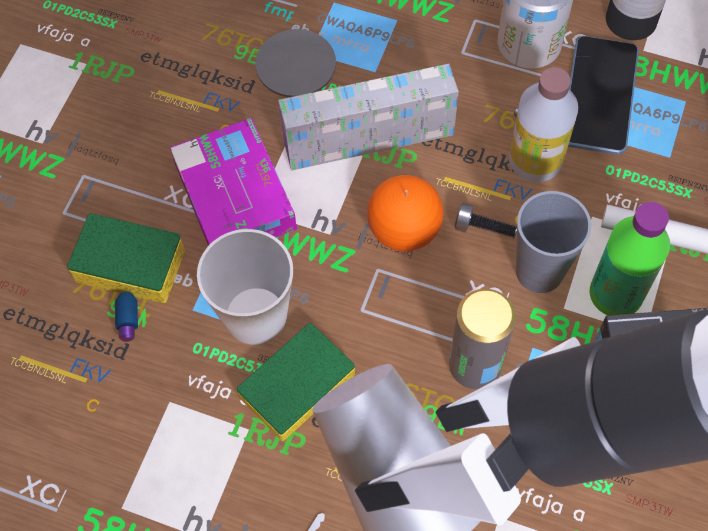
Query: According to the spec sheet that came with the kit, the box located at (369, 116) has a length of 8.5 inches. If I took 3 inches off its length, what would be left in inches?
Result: 5.5 inches
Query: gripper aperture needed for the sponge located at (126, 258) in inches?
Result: 3.3 inches
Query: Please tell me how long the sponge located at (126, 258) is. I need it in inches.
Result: 4.9 inches
